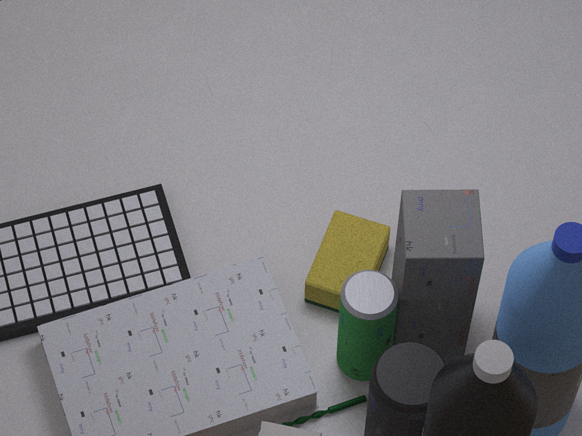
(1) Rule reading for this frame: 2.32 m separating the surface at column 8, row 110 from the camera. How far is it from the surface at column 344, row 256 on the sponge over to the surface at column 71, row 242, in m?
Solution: 0.37
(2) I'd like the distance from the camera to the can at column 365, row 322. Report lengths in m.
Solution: 1.95
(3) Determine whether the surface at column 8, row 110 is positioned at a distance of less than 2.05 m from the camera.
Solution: No.
